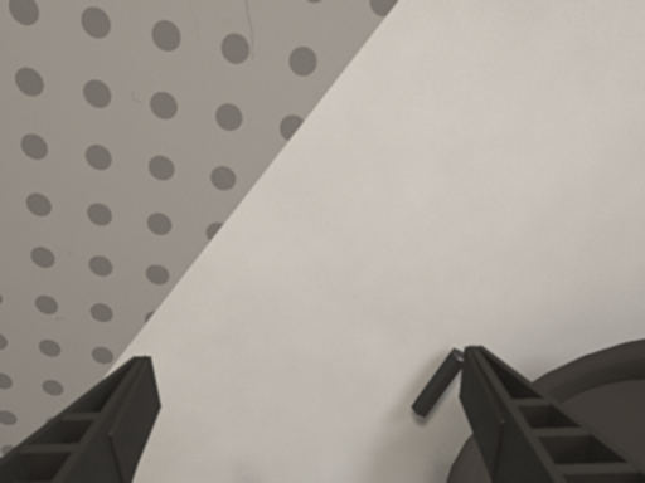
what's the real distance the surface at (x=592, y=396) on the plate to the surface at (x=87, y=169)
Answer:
8.3 inches
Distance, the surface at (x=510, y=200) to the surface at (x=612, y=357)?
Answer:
2.7 inches
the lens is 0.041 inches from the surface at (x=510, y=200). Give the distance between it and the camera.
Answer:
That 0.041 inches doesn't fit this picture. I'd estimate 6.5 inches.
